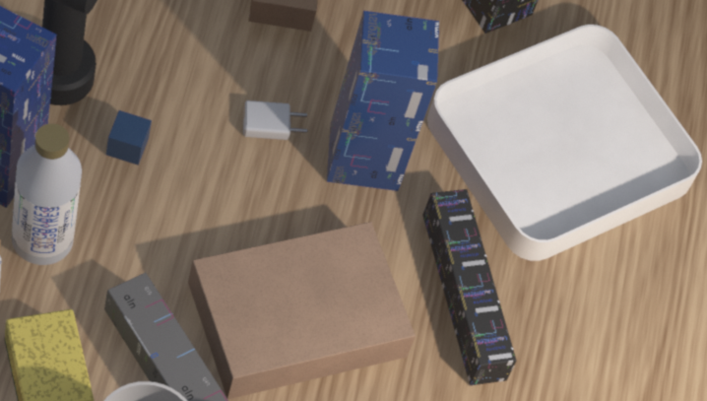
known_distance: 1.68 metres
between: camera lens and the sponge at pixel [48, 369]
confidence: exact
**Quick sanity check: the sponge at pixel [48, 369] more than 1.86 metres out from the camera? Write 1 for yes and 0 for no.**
0

